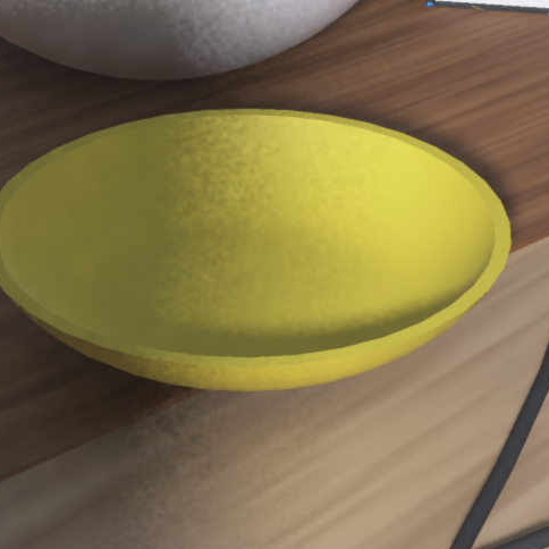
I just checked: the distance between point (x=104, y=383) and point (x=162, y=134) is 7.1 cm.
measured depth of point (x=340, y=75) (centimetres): 50.7
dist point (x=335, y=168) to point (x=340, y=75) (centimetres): 7.5
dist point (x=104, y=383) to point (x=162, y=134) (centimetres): 7.1
